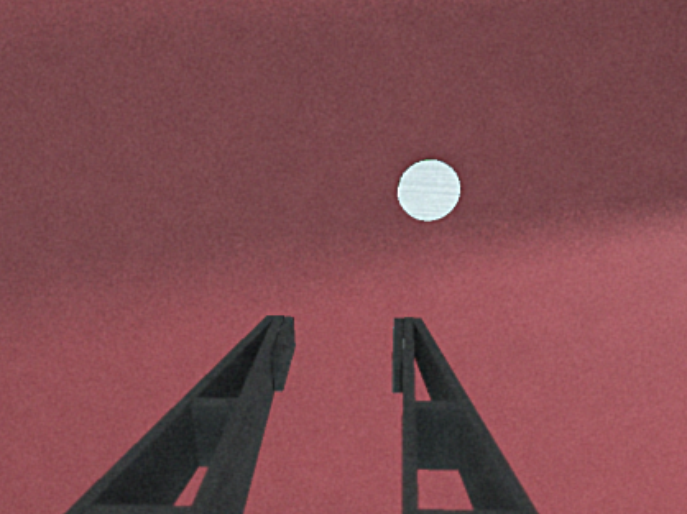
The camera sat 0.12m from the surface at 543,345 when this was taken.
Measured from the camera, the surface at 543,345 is 0.12m away.
